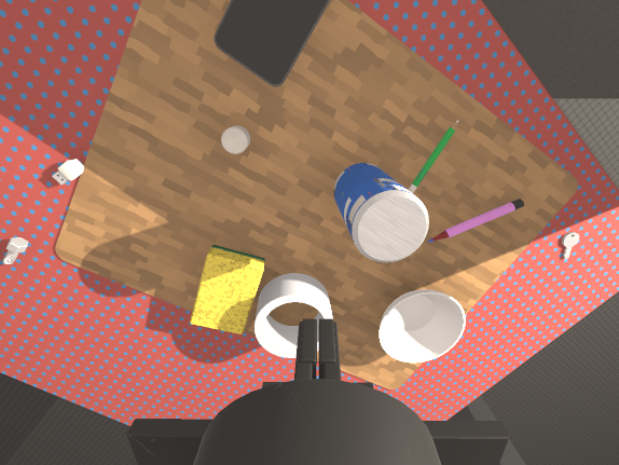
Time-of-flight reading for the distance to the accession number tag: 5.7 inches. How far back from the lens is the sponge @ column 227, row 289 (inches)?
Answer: 14.8
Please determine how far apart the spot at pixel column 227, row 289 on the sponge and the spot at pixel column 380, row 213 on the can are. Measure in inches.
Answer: 8.7
